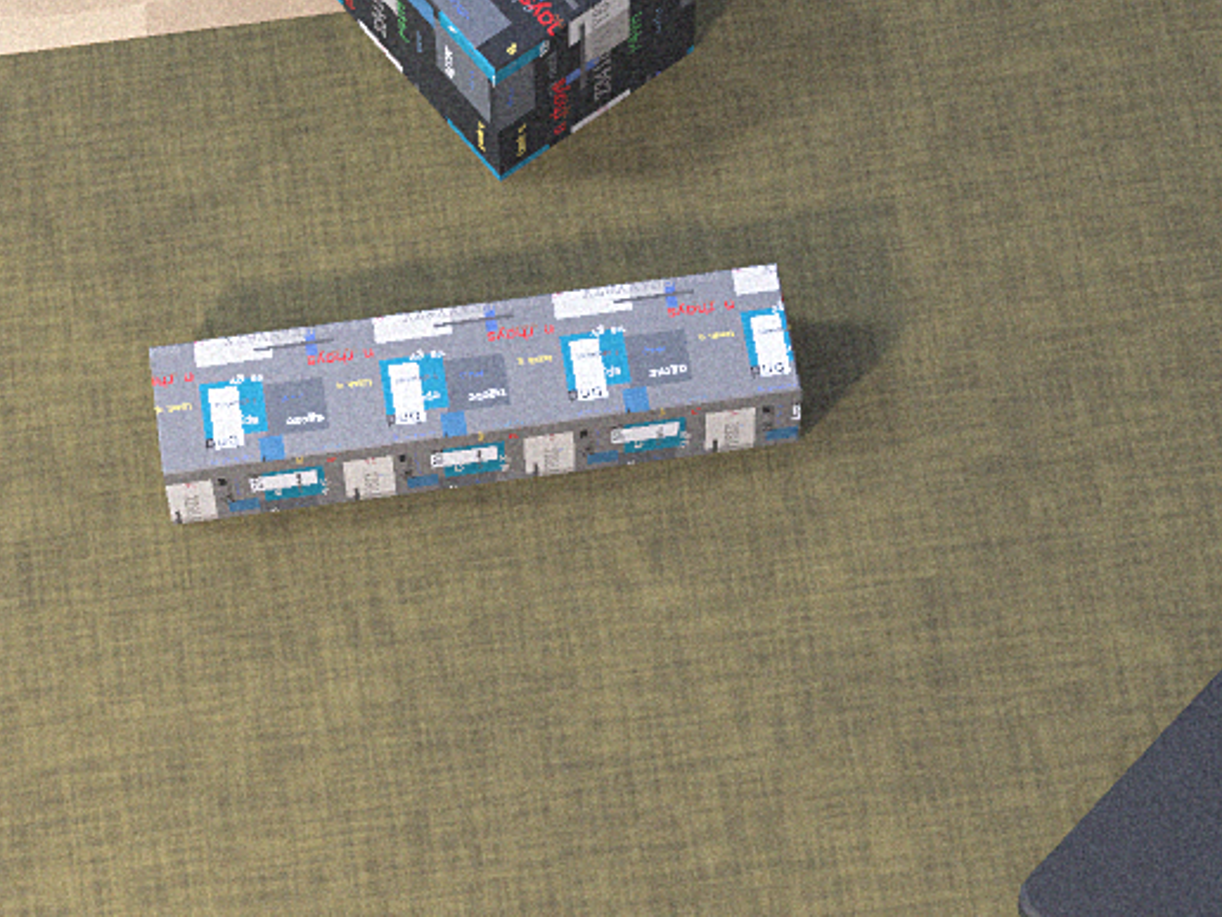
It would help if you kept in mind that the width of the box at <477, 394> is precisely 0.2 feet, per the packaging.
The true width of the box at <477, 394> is 0.2 feet.
